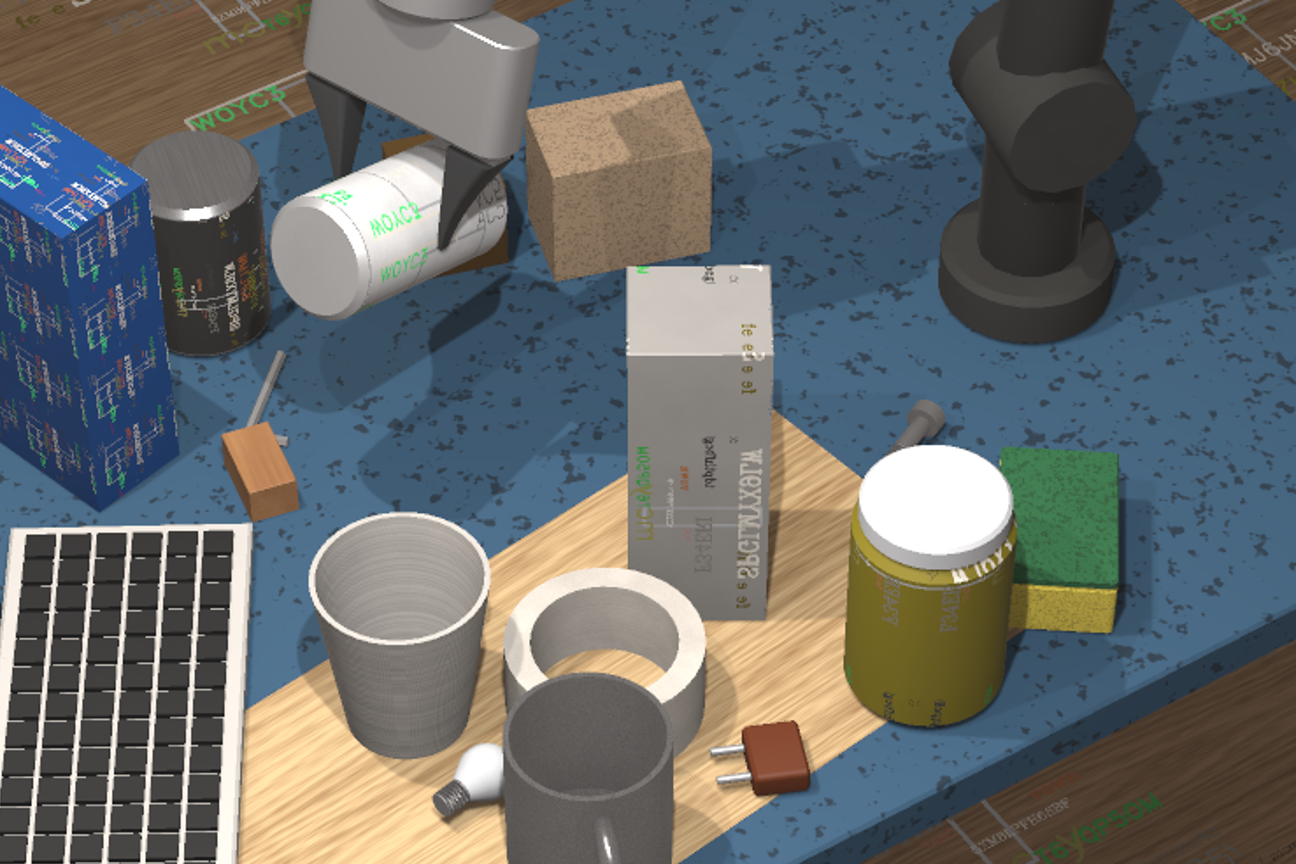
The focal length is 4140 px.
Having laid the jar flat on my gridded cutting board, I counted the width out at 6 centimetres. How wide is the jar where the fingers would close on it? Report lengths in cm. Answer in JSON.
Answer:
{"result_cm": 6}
